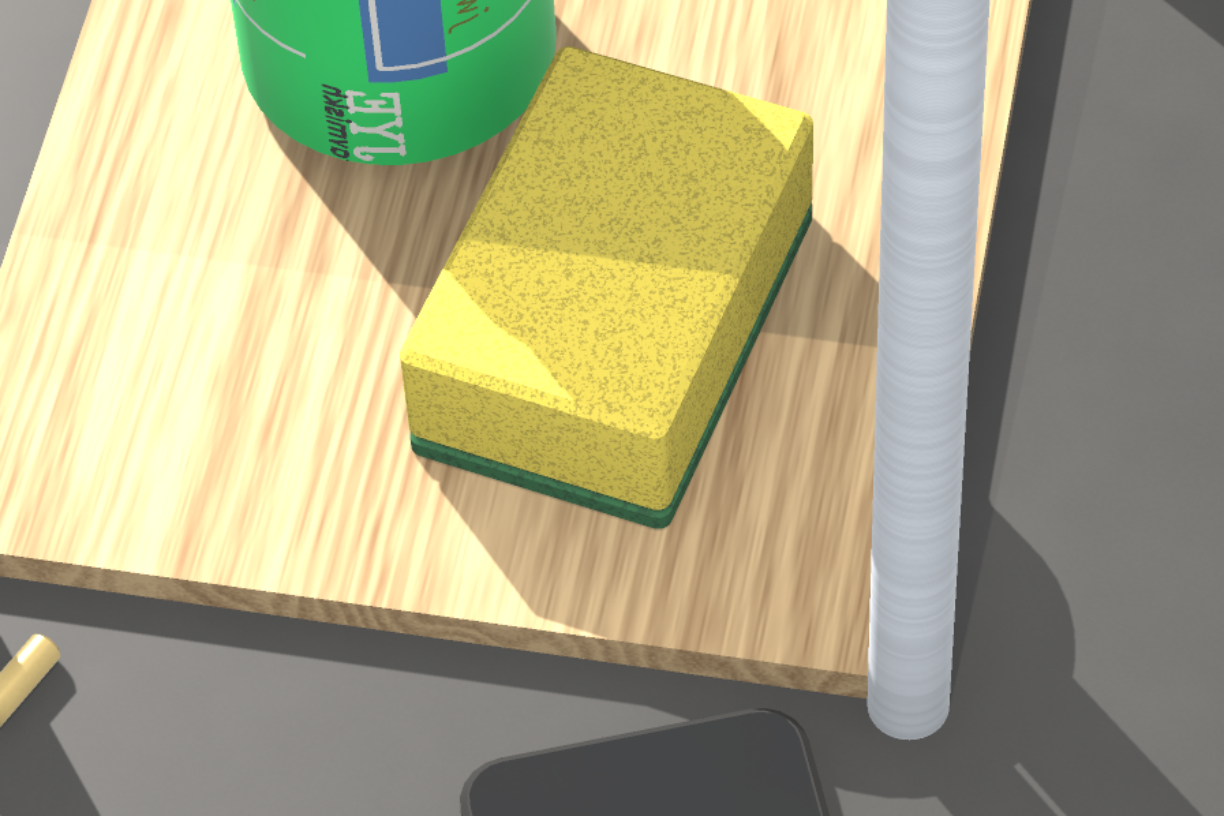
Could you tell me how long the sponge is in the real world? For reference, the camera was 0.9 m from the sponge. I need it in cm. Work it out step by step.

Depth = 90.0 cm (your figure)
Edges: (513, 484), (700, 83)
Size in the image = √((700 − 513)² + (484 − 83)²) = 442 px
Focal length ≈ 4290 px
Physical size = depth × size in the image ÷ focal length = 90.0 × 442 ÷ 4290 = 9.3 cm
